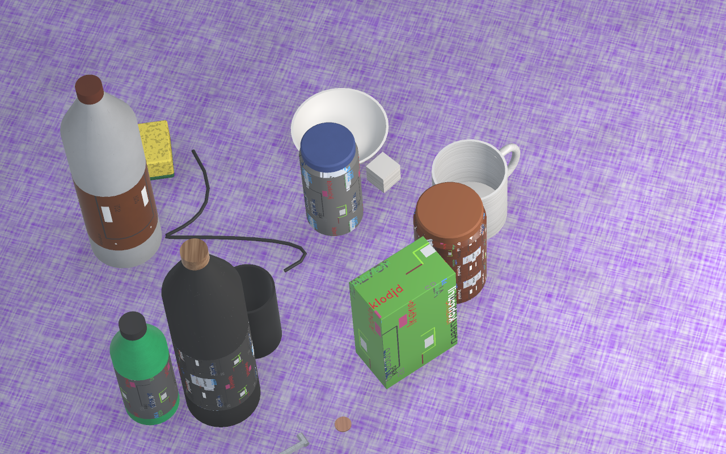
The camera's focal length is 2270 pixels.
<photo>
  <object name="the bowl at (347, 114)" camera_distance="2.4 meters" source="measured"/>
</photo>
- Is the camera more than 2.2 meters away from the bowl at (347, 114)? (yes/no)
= yes
